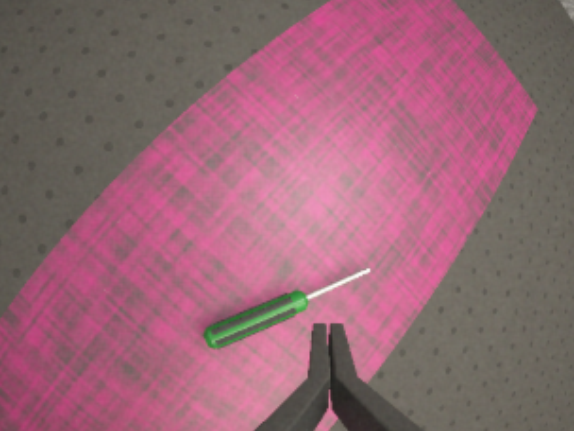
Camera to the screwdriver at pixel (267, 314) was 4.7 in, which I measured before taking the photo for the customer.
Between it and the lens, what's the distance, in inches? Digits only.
4.7

